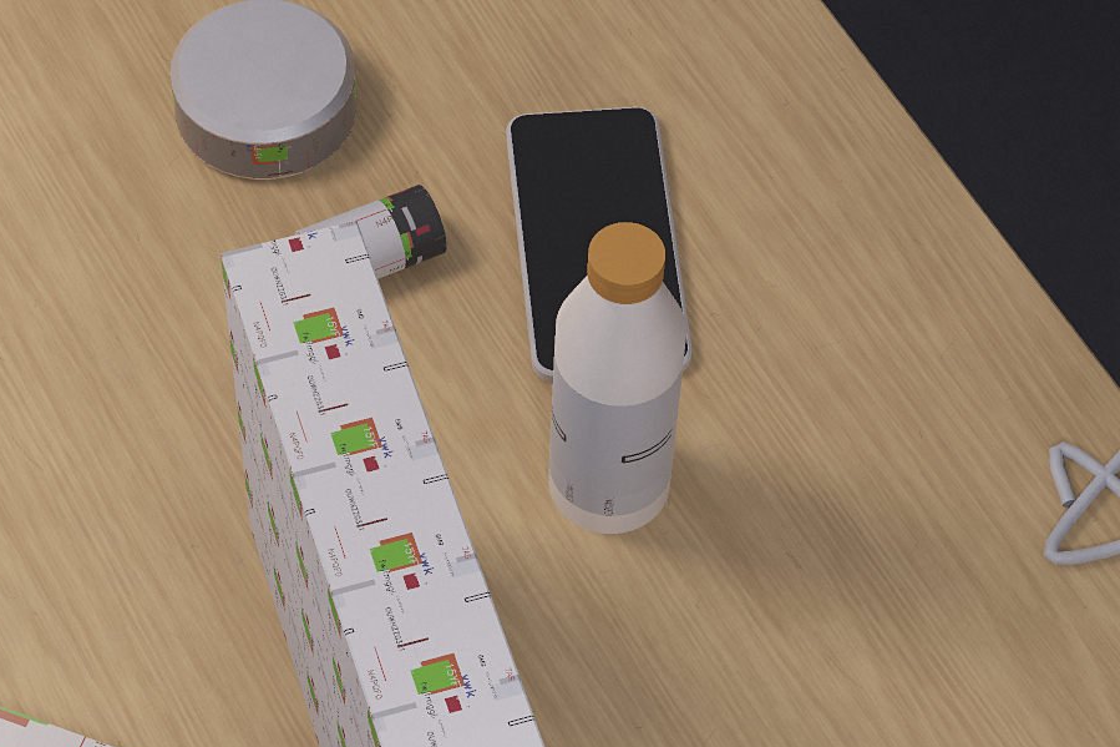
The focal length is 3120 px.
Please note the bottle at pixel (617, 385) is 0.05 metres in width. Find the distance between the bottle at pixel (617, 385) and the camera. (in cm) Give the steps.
Physical size = 5.0 cm (given)
Edge pixels: (553, 374), (681, 381)
Size in the image = sqrt((681 - 553)^2 + (381 - 374)^2) = 128 px
Depth = focal length * physical size / size in the image = 3120 * 5.0 / 128 = 121.9 cm
